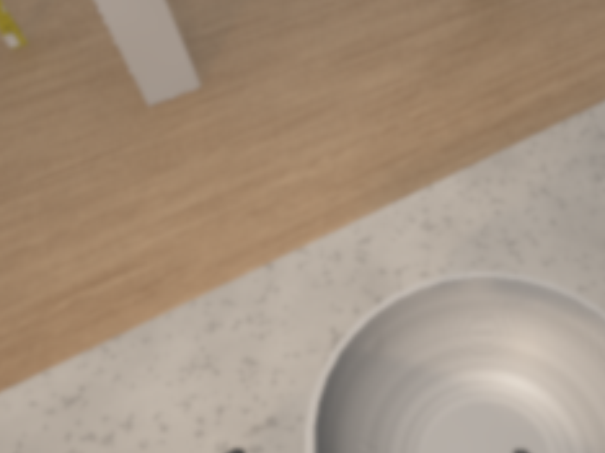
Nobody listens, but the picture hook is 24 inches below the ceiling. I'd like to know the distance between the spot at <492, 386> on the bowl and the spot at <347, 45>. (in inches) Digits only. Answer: 88.9
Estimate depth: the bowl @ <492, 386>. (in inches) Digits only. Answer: 9.5
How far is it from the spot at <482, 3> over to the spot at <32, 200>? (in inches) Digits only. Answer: 73.9
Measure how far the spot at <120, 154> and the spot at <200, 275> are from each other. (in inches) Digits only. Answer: 27.5
